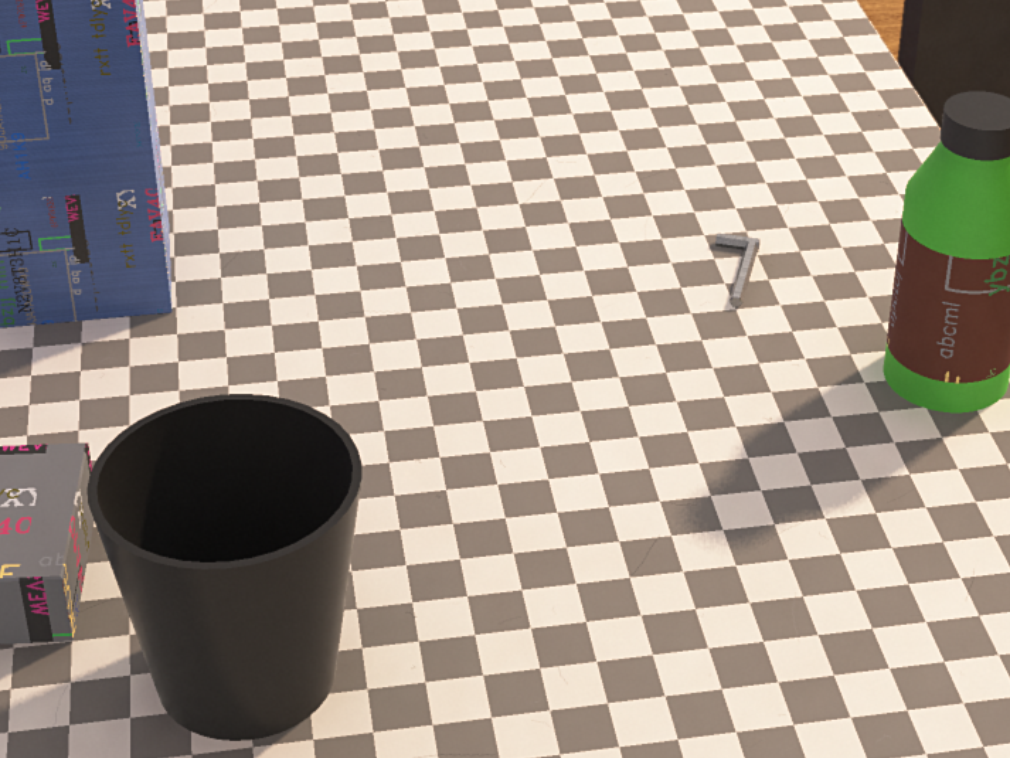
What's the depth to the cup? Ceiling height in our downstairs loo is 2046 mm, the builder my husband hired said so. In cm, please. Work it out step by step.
Physical size: about 11.1 cm
Edges: (194, 400), (310, 715)
Size in the image = sqrt((310 - 194)^2 + (715 - 400)^2) = 336 px
Focal length: about 2030 px
Depth = focal length * physical size / size in the image = 2030 * 11.1 / 336 = 67.1 cm
